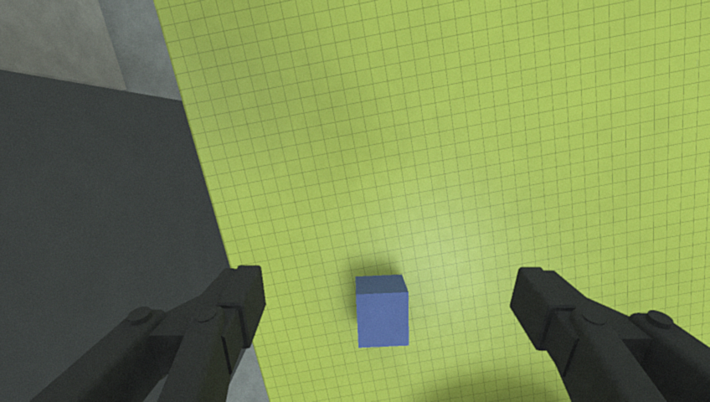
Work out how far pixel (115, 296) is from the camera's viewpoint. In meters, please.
0.564 m

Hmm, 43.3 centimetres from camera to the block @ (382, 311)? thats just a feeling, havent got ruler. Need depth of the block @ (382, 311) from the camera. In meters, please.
0.189 m

